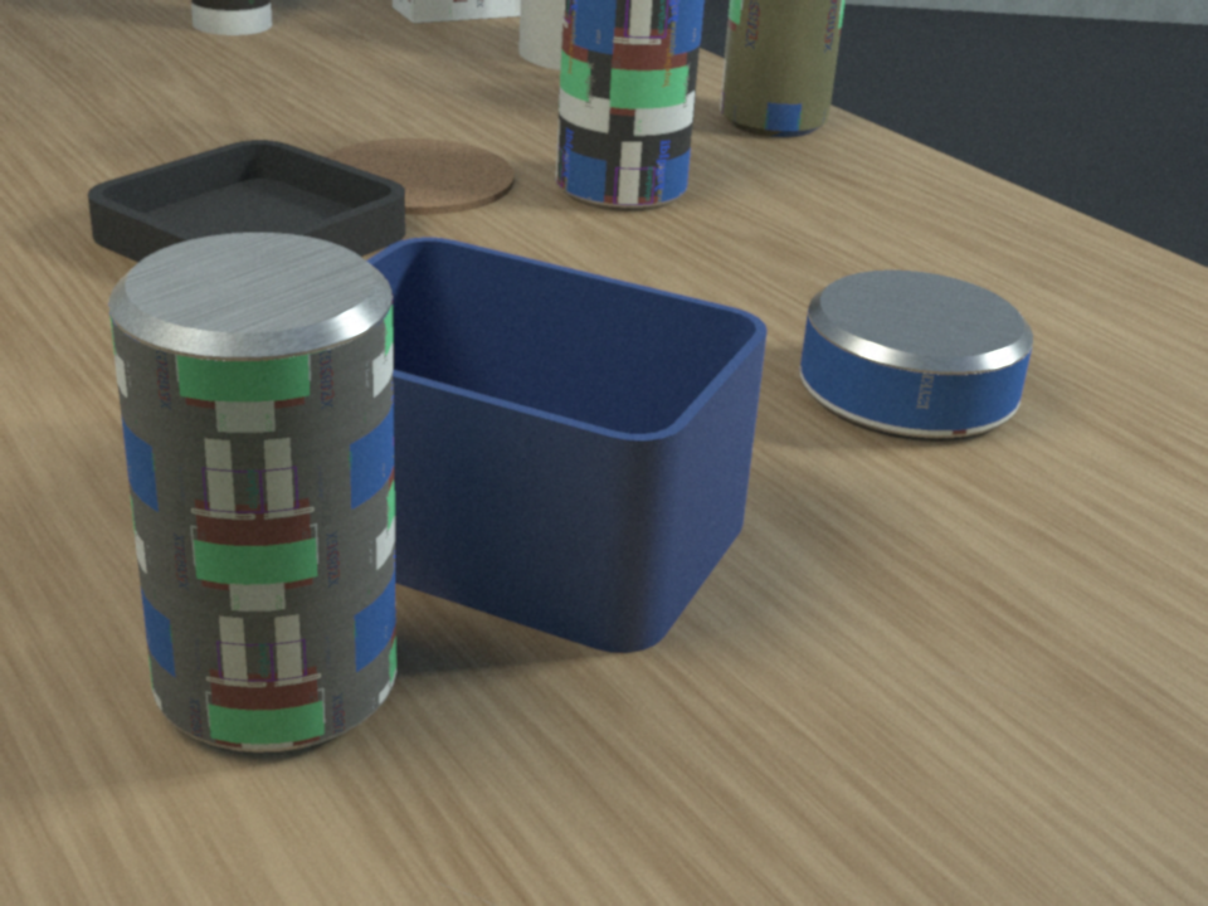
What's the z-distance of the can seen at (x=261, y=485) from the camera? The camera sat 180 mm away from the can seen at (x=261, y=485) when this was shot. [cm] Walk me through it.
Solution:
Distance = 18.0 cm (as stated)
Answer: 18.0 cm
